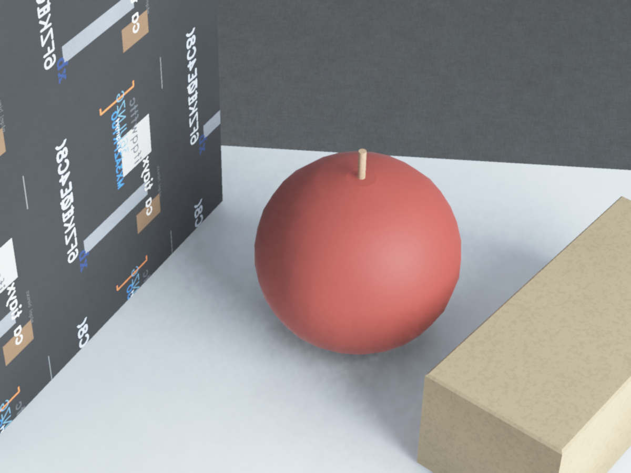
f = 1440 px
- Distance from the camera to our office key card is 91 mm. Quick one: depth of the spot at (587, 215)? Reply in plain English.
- I'd say 543 mm.
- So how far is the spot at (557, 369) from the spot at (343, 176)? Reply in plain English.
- It's about 91 mm.
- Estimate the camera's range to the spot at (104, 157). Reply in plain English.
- That's 456 mm.
